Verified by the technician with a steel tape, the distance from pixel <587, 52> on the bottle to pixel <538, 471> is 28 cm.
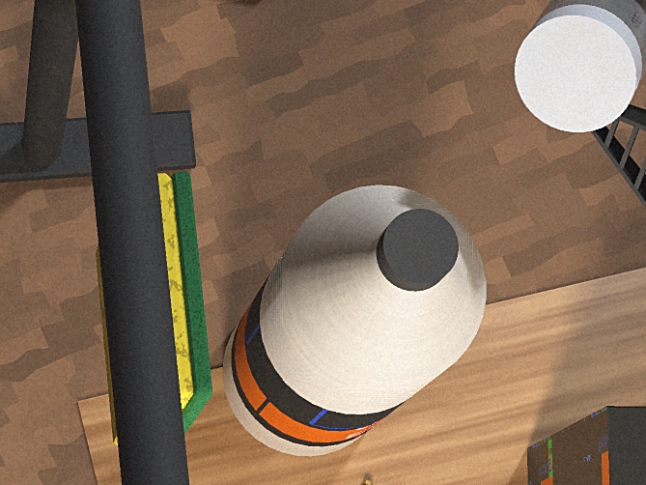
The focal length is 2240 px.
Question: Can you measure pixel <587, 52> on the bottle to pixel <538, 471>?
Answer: 28 cm

